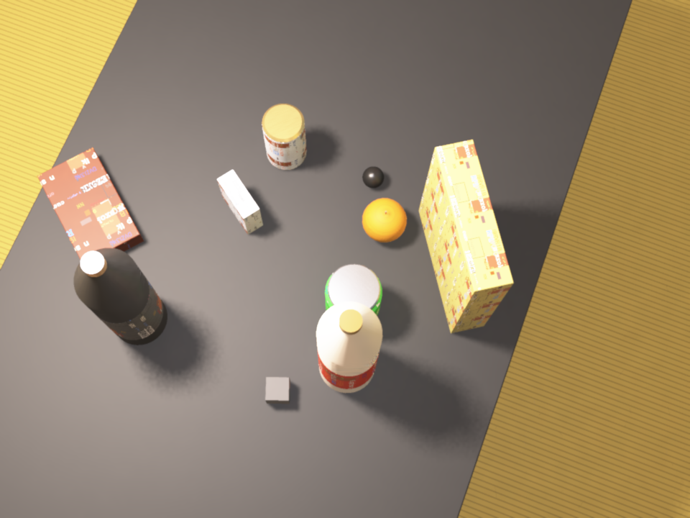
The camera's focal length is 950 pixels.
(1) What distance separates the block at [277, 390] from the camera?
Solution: 1.44m
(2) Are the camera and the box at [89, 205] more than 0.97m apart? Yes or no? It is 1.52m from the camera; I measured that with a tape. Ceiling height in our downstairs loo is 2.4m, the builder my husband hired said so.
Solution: yes
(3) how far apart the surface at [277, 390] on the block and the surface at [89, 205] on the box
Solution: 0.43m
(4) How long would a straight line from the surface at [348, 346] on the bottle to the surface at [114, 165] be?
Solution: 0.59m
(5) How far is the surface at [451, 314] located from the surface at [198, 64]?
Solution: 0.62m
